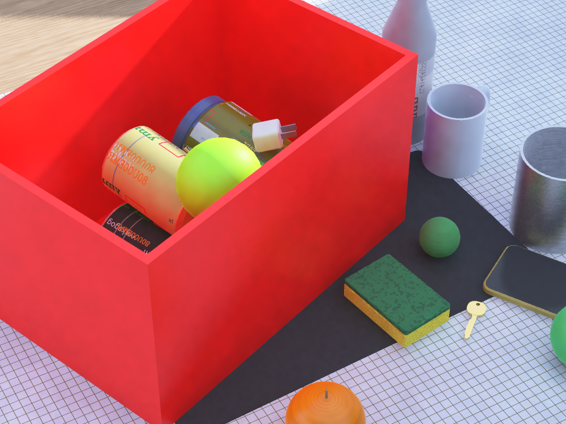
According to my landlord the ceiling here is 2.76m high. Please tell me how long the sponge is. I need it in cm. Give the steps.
Depth ≈ 140.1 cm
Opposite edges: (362, 269), (432, 330)
Span in the image = √((432 - 362)² + (330 - 269)²) = 93 px
Focal length ≈ 1400 px
Actual span = depth × span in the image / focal length = 140.1 × 93 / 1400 = 9.3 cm
